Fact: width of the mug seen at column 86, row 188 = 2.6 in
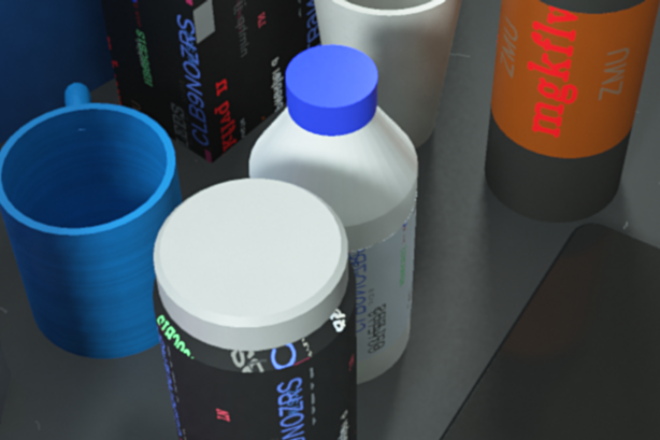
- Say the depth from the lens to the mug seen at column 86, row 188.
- 21.8 in
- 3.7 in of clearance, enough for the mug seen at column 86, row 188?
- yes
